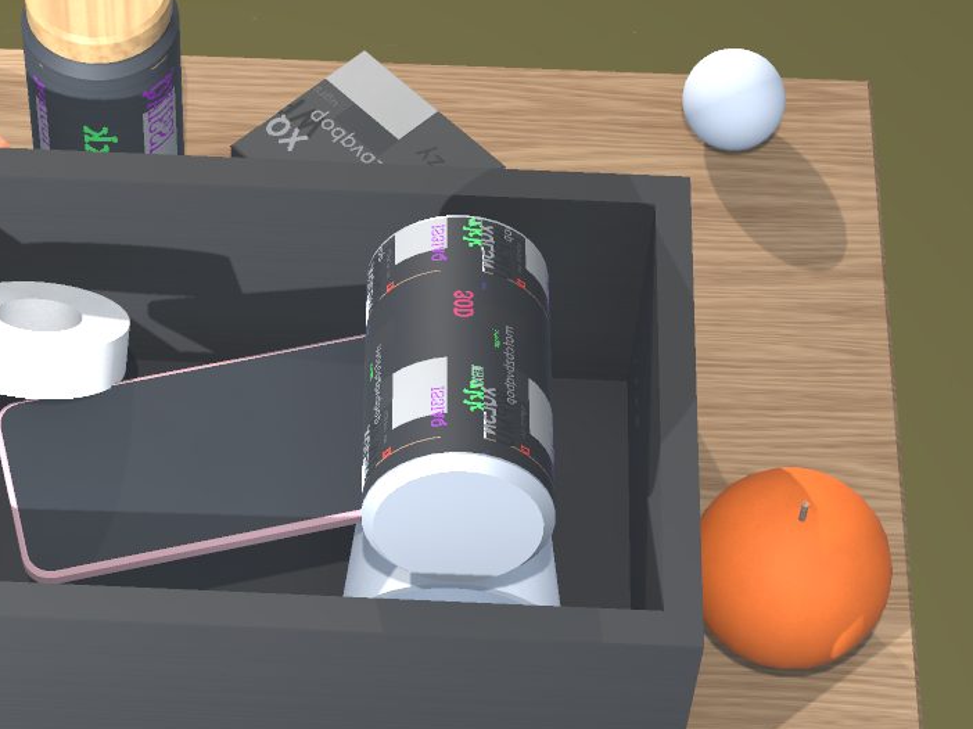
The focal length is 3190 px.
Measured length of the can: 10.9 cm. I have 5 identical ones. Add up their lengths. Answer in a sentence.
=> Going by the figure you gave, it's 54.5 cm.
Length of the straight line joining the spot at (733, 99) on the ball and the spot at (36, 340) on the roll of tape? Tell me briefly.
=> 27.5 cm
